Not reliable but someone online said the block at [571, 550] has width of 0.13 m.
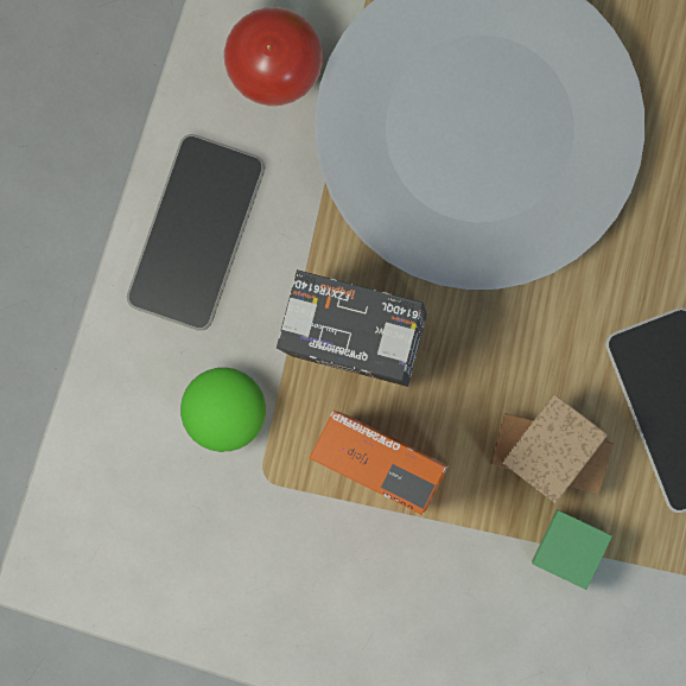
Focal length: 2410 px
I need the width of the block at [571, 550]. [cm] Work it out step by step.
Depth ≈ 187.1 cm
Edge pixels: (544, 536), (599, 562)
Apparent size = √((599 − 544)² + (562 − 536)²) = 61 px
True size = depth × apparent size / focal length = 187.1 × 61 / 2410 = 4.7 cm
